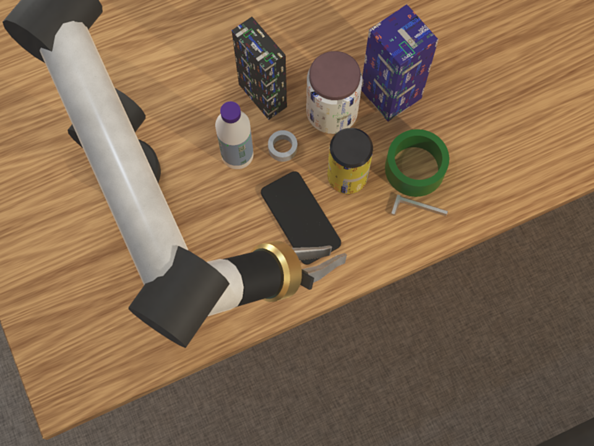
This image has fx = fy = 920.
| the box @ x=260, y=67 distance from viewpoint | 137.9 cm |
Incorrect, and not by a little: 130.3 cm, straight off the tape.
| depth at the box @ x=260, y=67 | 130.3 cm |
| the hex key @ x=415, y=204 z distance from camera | 139.8 cm |
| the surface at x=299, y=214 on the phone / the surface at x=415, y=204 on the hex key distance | 17.7 cm |
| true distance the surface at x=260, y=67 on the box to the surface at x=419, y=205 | 32.1 cm |
